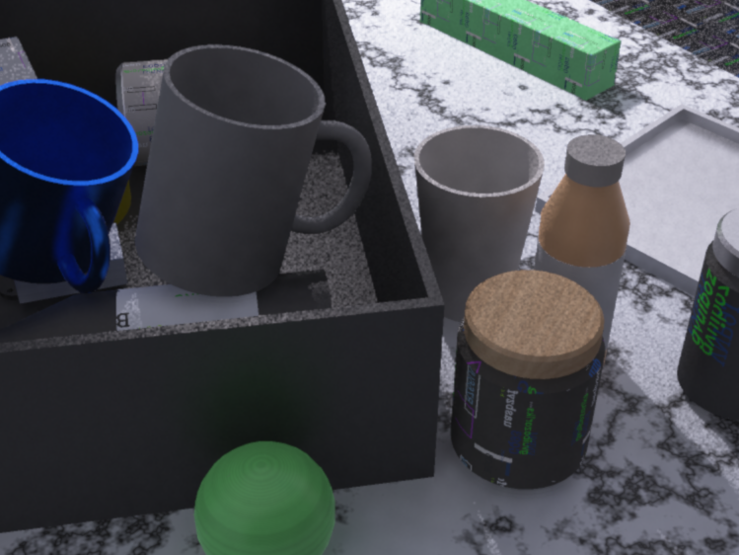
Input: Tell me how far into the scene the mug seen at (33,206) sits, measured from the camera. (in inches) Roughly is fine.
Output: around 23 in
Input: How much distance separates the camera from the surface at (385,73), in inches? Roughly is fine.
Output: around 36 in
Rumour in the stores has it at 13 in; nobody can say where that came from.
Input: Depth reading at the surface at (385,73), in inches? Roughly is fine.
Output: around 36 in
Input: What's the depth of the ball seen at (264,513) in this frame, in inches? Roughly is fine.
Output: around 19 in
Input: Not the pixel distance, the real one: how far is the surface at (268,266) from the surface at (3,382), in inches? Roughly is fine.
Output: around 6 in
